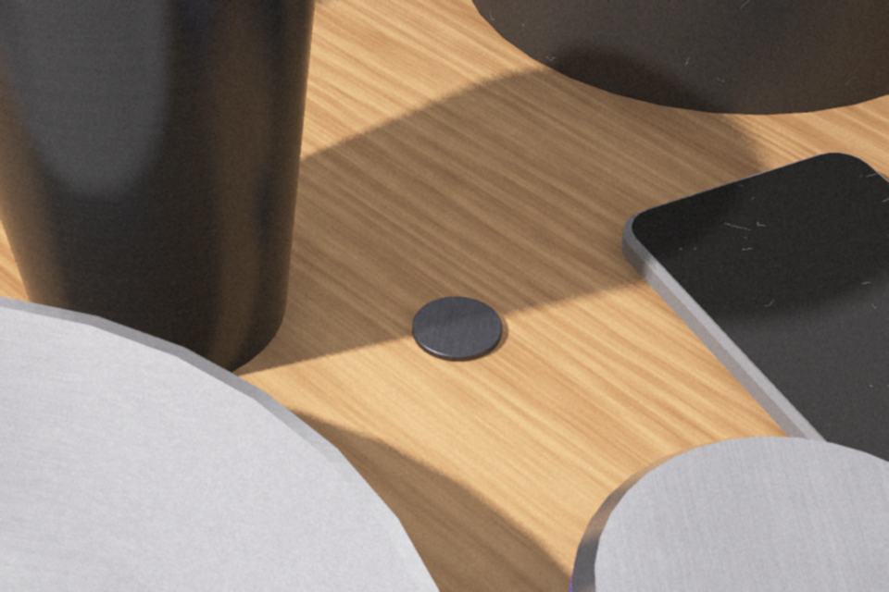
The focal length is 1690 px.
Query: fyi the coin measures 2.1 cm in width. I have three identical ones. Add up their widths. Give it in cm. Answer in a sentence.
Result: That would be 6.3 cm.
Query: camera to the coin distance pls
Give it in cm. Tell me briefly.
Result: 40 cm from the camera.
